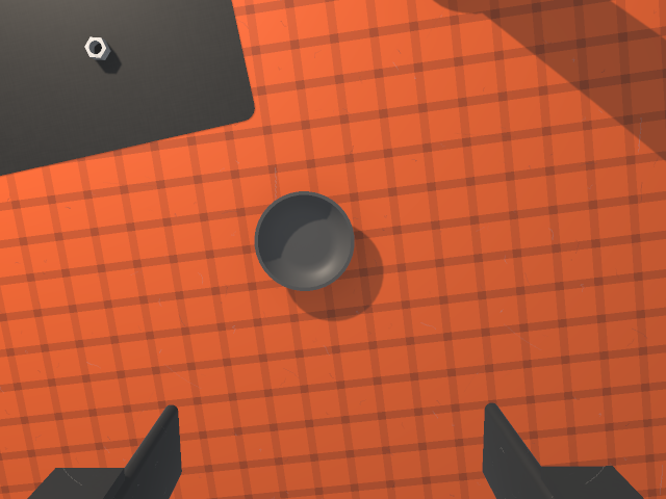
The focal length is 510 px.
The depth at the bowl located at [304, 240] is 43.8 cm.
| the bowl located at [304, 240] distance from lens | 43.8 cm |
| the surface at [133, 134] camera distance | 43.3 cm |
